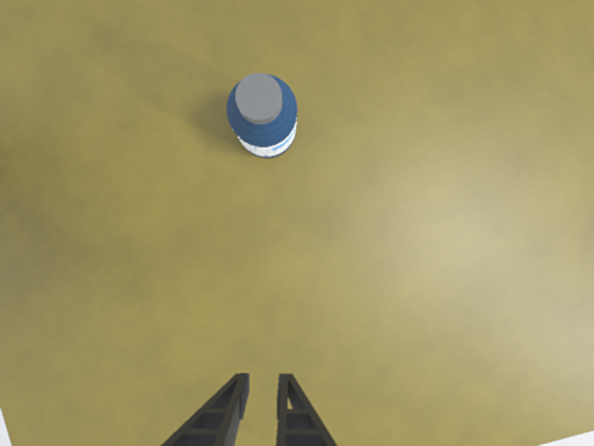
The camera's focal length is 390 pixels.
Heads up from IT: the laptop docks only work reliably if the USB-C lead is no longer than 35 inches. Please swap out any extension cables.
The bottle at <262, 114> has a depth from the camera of 9.8 inches.
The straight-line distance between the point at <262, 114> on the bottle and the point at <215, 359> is 9.2 inches.
